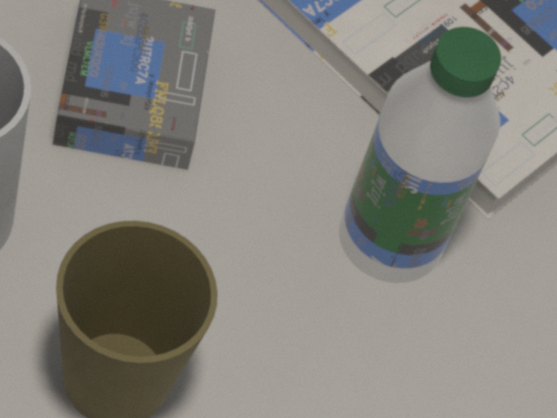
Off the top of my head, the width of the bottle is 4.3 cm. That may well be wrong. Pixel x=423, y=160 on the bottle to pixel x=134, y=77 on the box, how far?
17.6 cm
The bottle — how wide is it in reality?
5.3 cm
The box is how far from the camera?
109.1 cm
